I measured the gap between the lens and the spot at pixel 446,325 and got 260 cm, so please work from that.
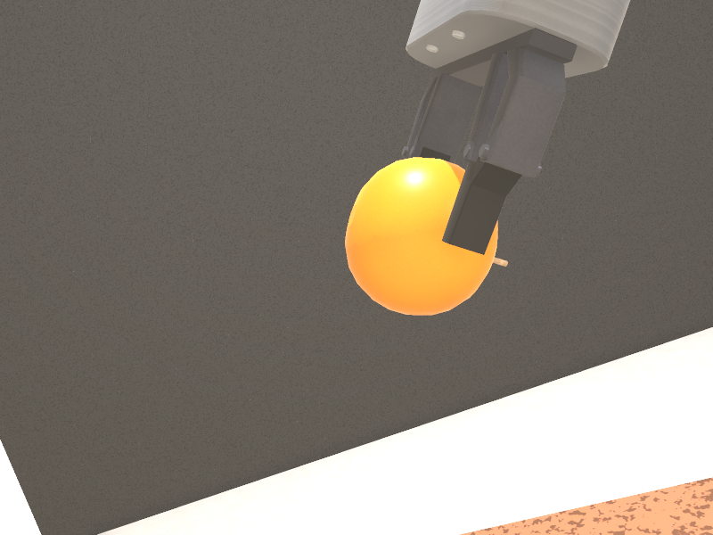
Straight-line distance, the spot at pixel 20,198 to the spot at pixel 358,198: 242.5 cm.
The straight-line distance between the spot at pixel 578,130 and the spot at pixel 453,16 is 247.4 cm.
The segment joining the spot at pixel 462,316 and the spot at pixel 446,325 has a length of 6.8 cm.
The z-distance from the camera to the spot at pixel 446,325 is 260 cm.
